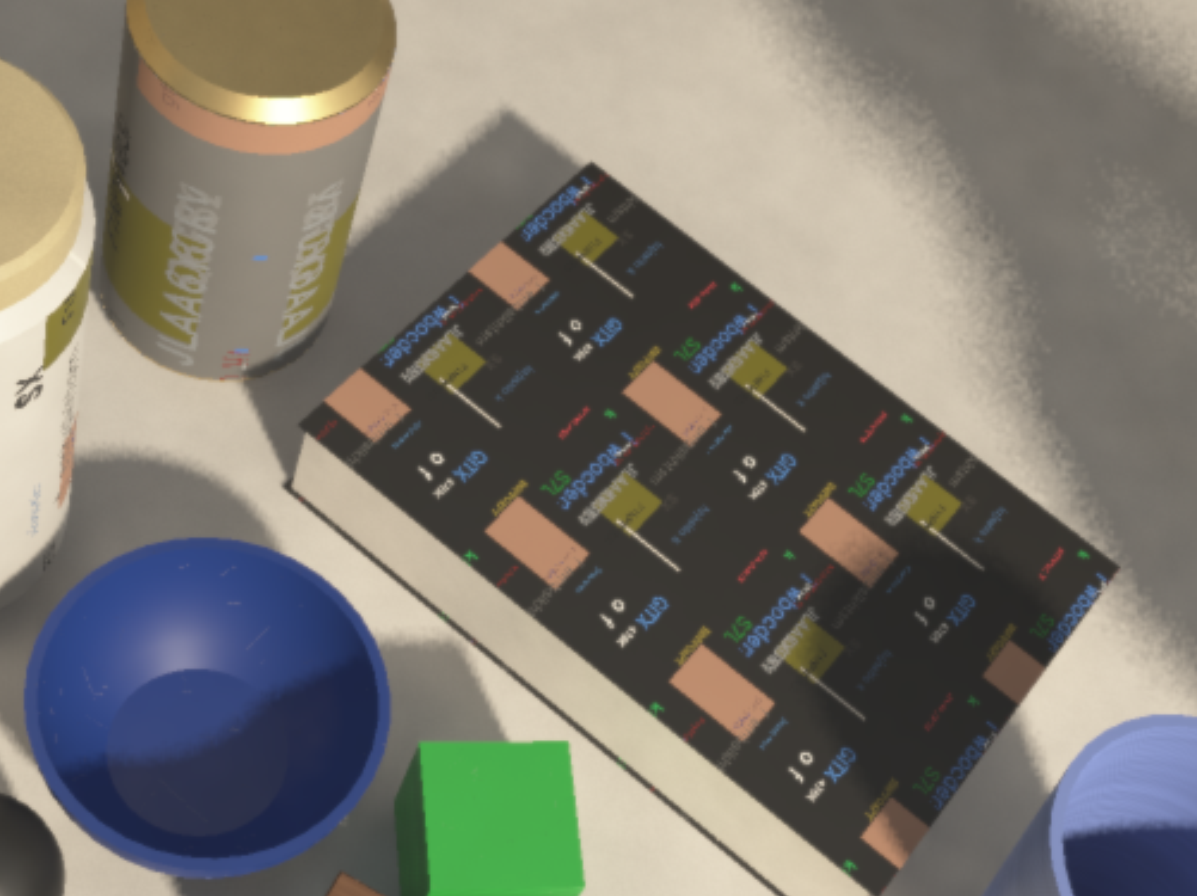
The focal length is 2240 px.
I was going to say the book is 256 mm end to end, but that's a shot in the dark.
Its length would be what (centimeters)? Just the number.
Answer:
19.1
